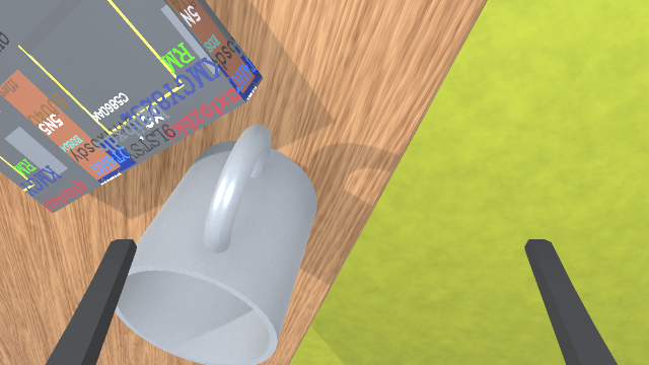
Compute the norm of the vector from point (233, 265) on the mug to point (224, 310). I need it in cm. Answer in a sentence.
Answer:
It comes to 6.9 centimetres.
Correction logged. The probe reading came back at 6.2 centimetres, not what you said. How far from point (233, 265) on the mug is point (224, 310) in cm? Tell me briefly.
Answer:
Straight line: 6.2 centimetres.
